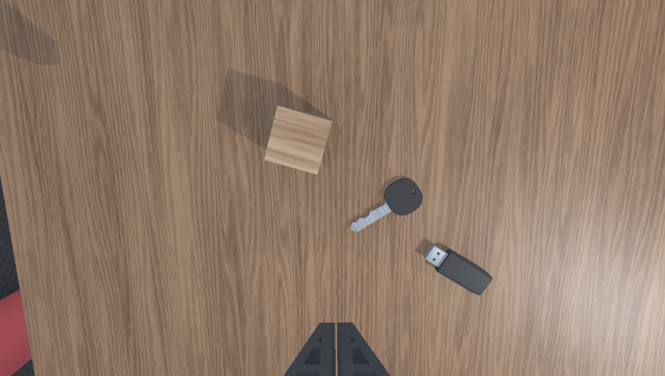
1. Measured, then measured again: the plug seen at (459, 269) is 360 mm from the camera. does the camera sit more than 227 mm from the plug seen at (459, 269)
yes
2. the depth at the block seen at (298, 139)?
approx. 307 mm
